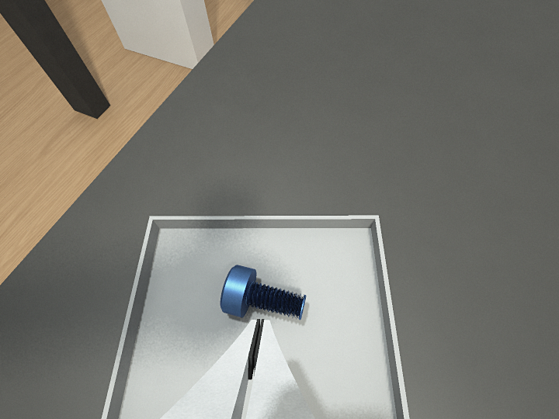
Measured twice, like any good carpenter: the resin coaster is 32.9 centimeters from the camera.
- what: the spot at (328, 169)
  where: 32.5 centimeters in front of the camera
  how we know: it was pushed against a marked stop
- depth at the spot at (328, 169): 32.5 centimeters.
